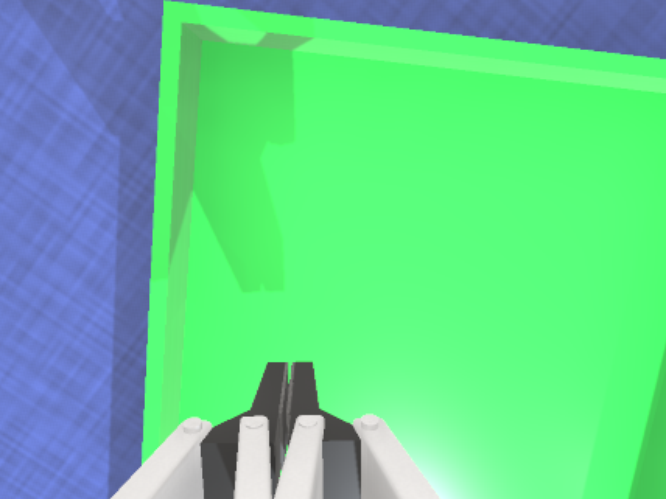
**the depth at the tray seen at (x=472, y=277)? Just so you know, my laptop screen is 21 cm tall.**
The depth of the tray seen at (x=472, y=277) is 17.8 cm.

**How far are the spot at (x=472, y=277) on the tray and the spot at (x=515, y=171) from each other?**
The spot at (x=472, y=277) on the tray and the spot at (x=515, y=171) are 4 cm apart.

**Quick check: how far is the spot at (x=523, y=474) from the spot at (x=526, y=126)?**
The vector from the spot at (x=523, y=474) to the spot at (x=526, y=126) has a length of 13.5 cm.

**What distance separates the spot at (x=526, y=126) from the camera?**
Along the camera's viewing axis, the spot at (x=526, y=126) is 16.7 cm out.

